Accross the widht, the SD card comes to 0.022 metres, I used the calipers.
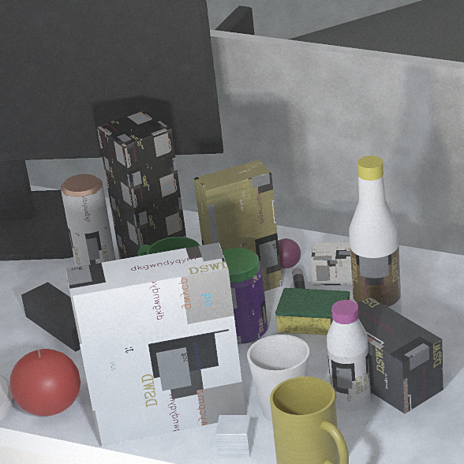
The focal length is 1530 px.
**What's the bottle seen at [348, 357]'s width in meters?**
0.05 metres

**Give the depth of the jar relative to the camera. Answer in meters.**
1.86 metres

